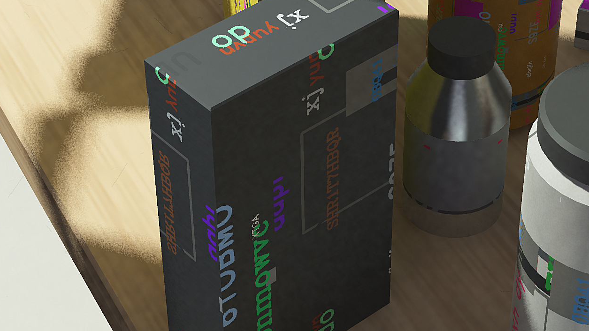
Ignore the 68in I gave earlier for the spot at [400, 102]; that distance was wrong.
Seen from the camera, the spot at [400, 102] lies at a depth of 35in.
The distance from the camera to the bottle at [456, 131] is 30in.
